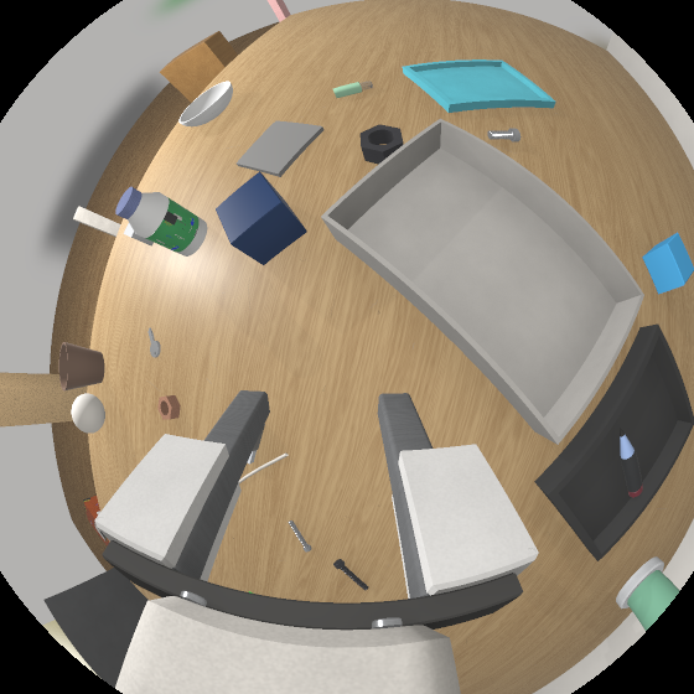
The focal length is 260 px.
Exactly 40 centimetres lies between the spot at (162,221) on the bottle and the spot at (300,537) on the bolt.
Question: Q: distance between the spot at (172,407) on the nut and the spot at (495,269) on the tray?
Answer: It comes to 40.1 centimetres.

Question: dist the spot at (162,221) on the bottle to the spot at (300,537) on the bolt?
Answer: From what you told me, 40 centimetres.

